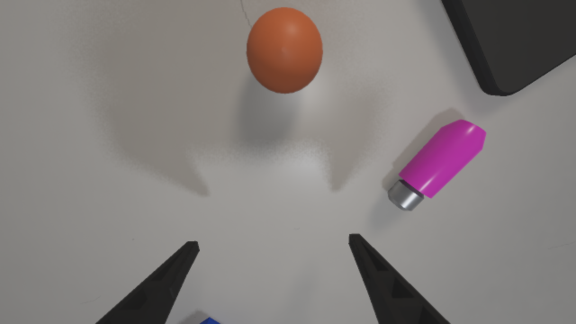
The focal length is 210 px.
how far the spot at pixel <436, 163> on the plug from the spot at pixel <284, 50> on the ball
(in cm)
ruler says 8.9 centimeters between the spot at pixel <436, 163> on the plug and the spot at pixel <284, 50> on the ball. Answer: It comes to 8.9 centimeters.
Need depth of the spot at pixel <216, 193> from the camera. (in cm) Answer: It's 12.9 centimeters away.
